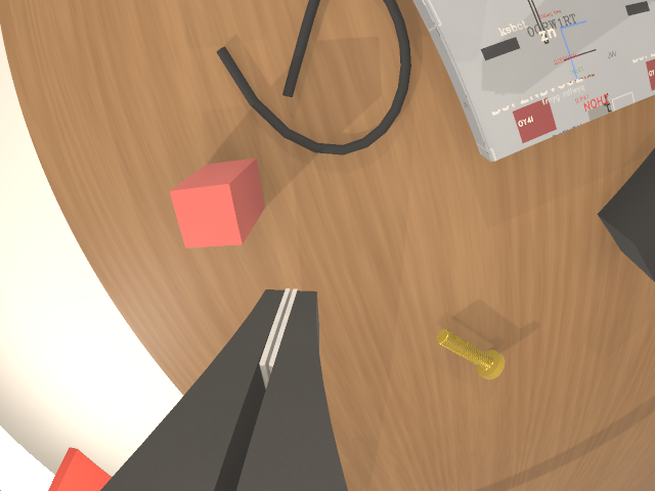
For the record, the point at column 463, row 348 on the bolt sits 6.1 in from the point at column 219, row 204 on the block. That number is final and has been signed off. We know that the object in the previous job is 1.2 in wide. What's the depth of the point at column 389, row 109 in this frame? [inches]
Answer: That's 5.6 in.
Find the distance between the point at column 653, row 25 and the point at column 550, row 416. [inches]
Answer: I get 12.3 in.
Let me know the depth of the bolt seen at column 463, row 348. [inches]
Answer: Depth: 7.5 in.
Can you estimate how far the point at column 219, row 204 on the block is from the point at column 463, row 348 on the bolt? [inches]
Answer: That's given as 6.1 in.
